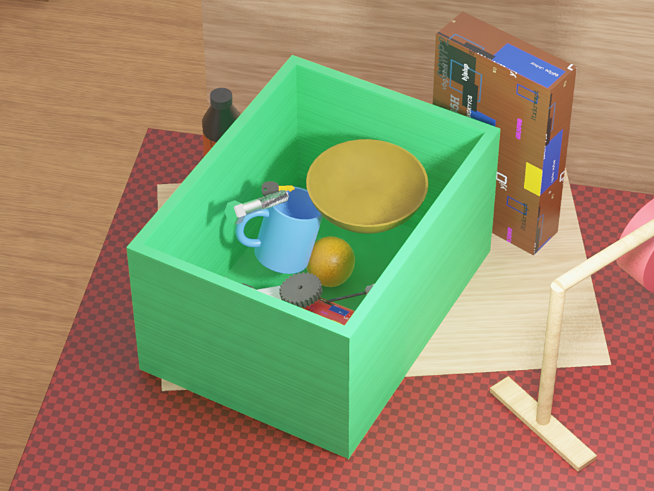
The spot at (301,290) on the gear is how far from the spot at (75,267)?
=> Around 1.2 m.
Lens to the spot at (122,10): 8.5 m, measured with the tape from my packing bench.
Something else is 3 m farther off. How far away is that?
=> 11.5 m.
